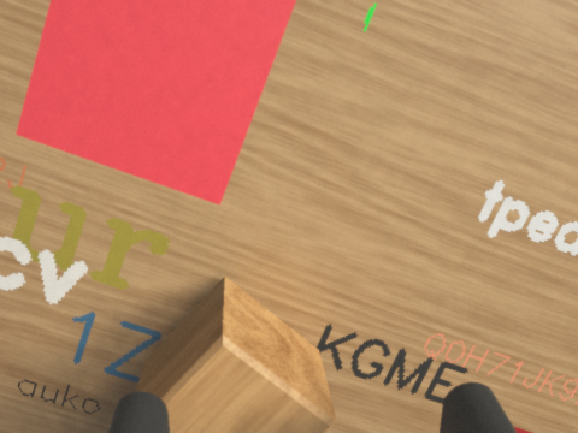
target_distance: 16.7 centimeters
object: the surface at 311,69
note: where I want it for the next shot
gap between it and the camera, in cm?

The depth is 14.4 centimeters.

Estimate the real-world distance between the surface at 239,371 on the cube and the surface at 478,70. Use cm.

roughly 9 centimeters

